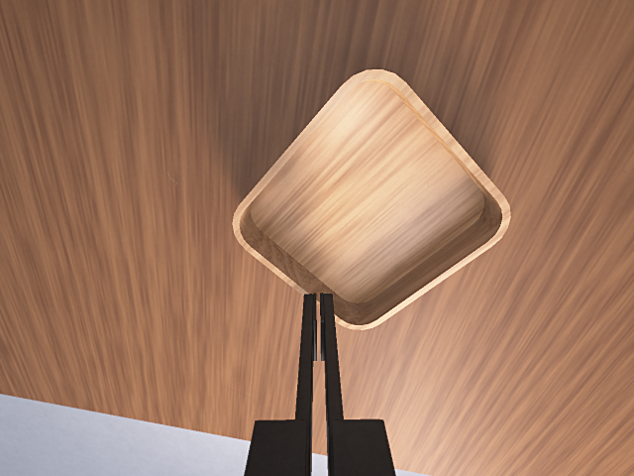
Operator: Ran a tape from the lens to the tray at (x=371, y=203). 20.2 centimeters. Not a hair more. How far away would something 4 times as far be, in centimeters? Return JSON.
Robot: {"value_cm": 80.8}
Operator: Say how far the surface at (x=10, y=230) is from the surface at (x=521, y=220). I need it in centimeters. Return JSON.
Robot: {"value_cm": 38.8}
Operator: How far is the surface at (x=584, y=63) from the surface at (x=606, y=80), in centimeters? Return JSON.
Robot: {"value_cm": 1.6}
